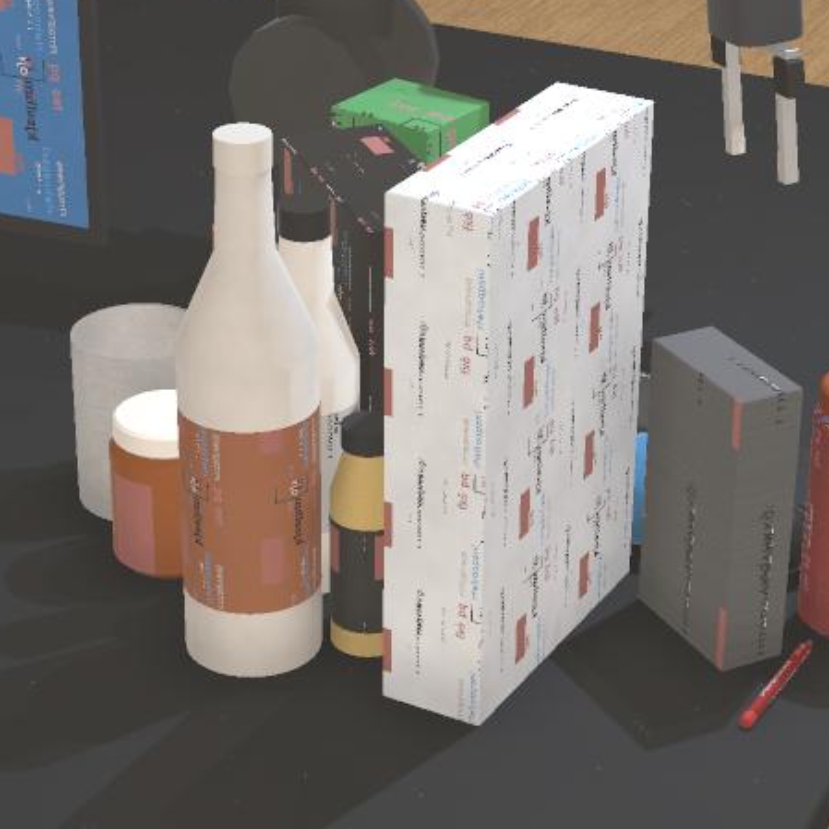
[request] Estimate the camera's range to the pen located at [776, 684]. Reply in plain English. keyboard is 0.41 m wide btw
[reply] About 1.4 m from the camera.
